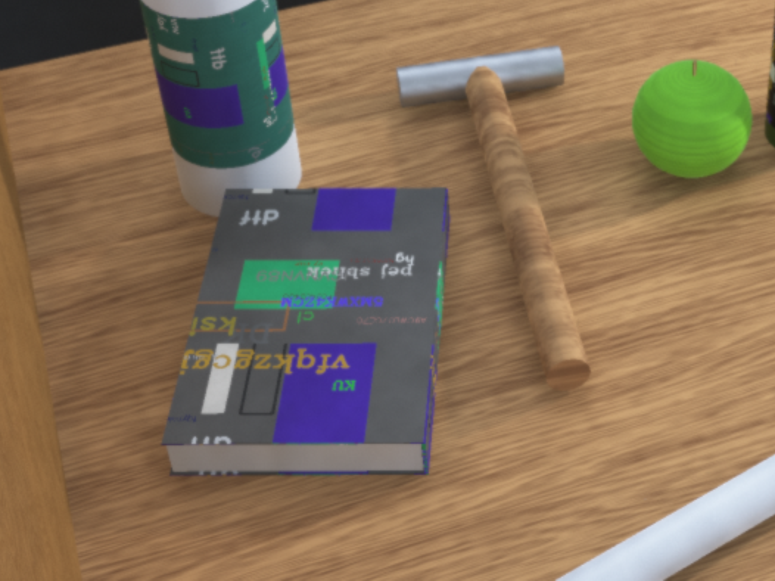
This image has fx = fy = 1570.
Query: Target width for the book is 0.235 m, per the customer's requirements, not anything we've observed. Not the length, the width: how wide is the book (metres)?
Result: roughly 0.136 m
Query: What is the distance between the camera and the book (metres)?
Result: It's roughly 0.856 m from the lens.
